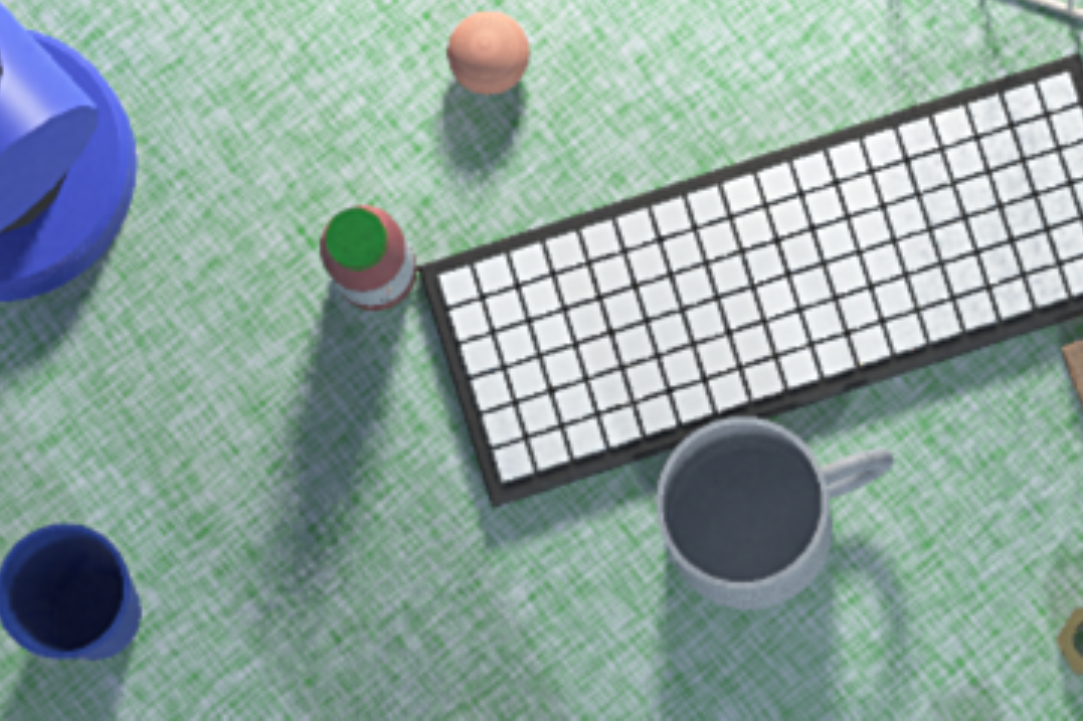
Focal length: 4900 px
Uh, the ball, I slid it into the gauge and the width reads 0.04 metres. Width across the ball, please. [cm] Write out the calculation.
True size = 4.0 cm (your figure)
No estimate is needed, so the answer is 4.0 cm.
